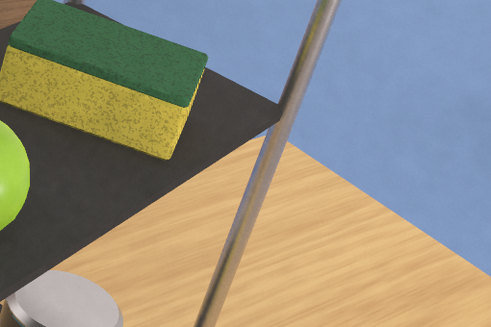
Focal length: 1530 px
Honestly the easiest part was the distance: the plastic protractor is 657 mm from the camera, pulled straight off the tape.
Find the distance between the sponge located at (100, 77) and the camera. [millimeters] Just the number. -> 819
